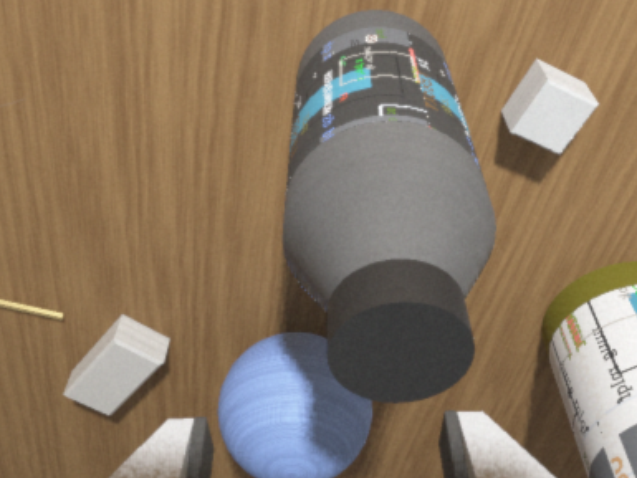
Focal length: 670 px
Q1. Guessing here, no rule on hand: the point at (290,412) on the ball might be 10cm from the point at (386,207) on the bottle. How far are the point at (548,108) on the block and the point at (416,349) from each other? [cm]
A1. 11.9 cm.

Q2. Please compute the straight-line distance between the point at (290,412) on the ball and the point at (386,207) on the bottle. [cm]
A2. 13.6 cm.

